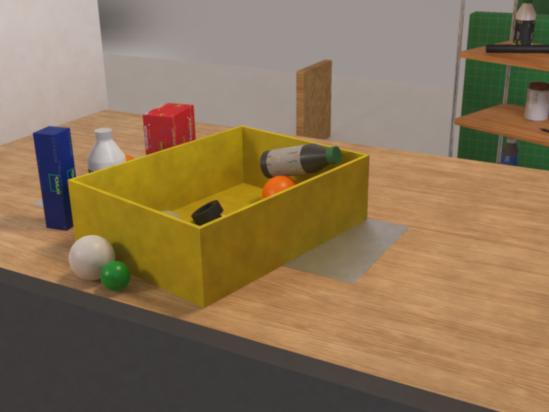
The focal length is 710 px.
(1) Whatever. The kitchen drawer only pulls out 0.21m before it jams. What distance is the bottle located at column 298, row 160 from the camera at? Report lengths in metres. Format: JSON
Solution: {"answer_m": 1.232}
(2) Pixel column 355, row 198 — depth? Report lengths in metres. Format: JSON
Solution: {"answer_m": 1.22}
